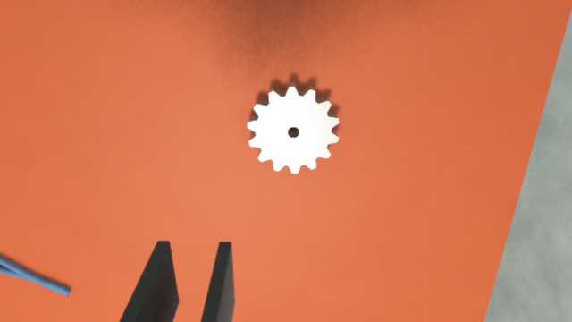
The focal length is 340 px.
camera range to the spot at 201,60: 15.8 centimetres.
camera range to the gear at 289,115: 16.1 centimetres.
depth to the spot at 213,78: 16.1 centimetres.
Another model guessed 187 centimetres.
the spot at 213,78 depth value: 16.1 centimetres.
